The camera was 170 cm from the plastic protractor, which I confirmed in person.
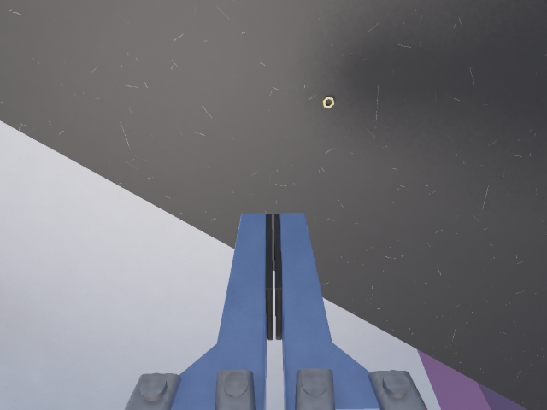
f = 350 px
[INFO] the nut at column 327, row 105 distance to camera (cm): 32.7
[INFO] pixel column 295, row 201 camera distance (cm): 38.8
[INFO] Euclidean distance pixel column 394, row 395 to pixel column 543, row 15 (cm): 36.1
